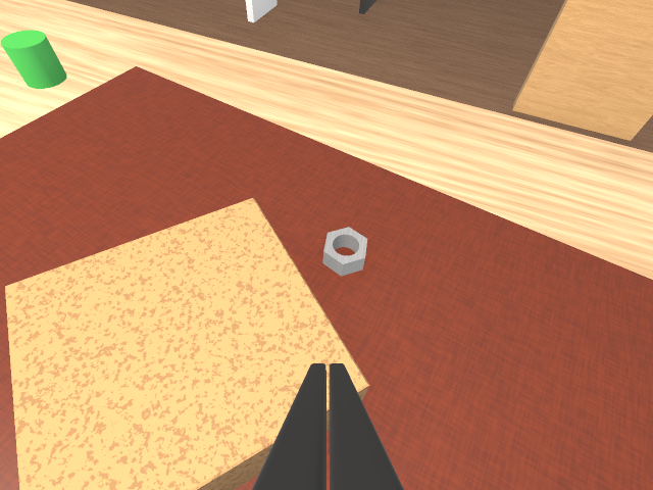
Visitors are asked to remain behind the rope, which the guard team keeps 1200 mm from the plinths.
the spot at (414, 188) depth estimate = 280 mm
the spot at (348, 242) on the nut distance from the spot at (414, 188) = 79 mm
